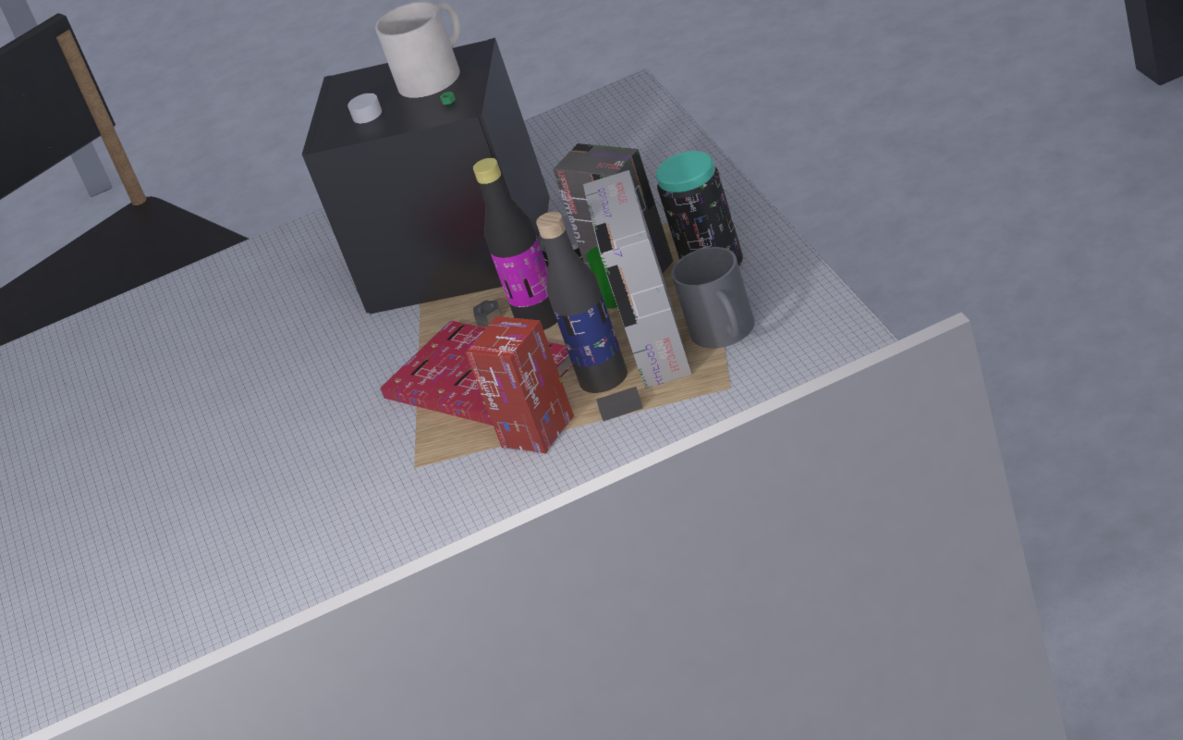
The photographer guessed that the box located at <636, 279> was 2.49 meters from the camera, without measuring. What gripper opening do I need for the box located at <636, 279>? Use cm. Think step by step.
Depth ≈ 274.5 cm
Opposite edges: (611, 287), (661, 272)
Apparent size = sqrt((661 - 611)^2 + (287 - 272)^2) = 52 px
Focal length ≈ 2400 px
Physical size = depth * apparent size / focal length = 274.5 * 52 / 2400 = 5.9 cm
